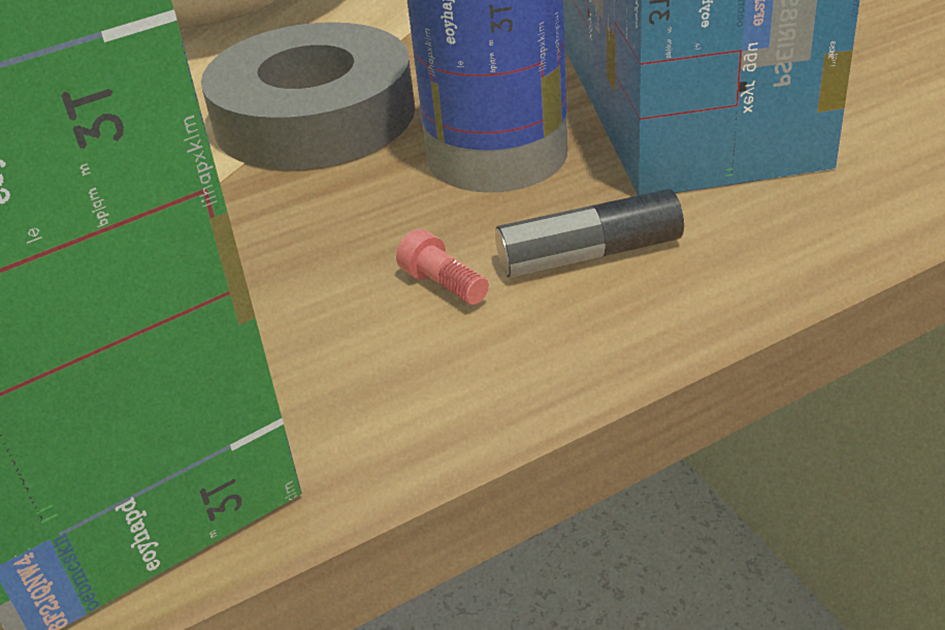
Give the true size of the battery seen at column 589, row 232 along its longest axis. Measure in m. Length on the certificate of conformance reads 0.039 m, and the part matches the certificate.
0.039 m
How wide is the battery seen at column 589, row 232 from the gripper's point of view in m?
0.011 m
